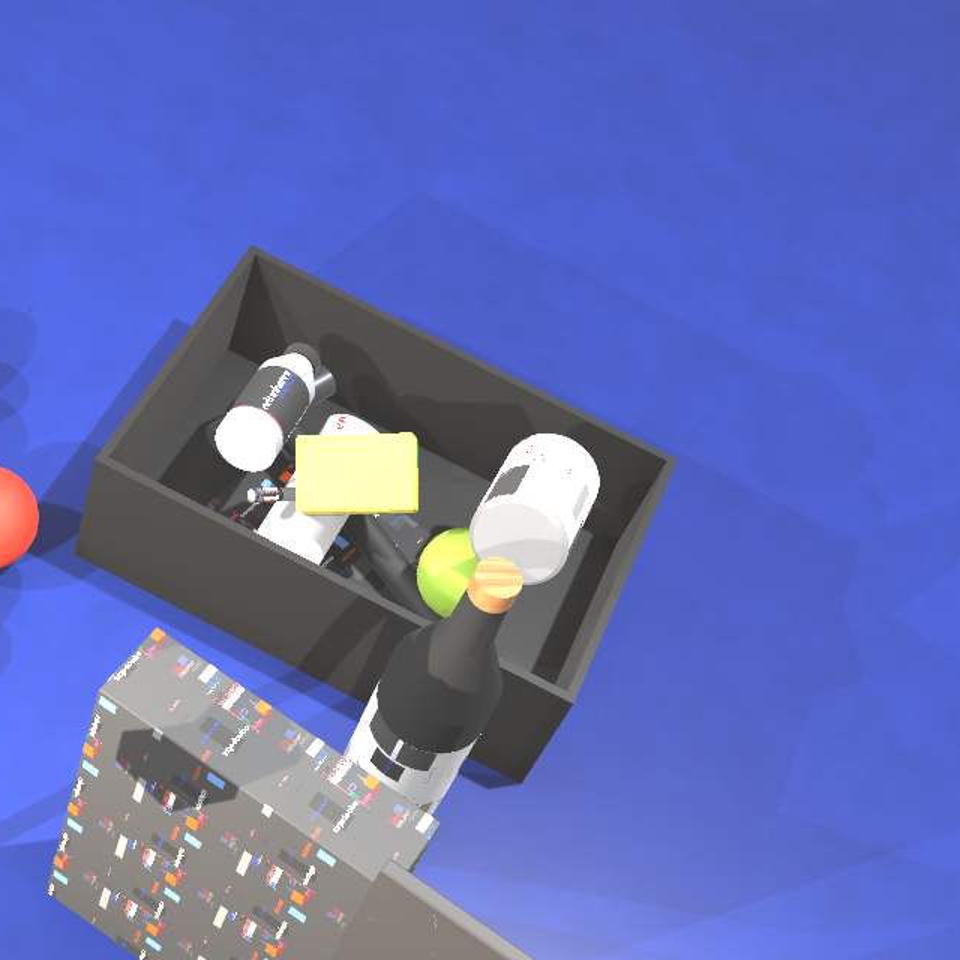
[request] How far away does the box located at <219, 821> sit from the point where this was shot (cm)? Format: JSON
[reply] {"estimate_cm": 107.5}
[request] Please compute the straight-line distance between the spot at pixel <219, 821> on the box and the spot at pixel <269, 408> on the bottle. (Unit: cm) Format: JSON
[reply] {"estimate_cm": 40.7}
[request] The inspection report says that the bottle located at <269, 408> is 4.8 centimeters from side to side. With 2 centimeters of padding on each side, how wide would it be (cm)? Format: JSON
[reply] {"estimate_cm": 8.8}
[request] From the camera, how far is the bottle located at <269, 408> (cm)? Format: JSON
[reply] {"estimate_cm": 142.3}
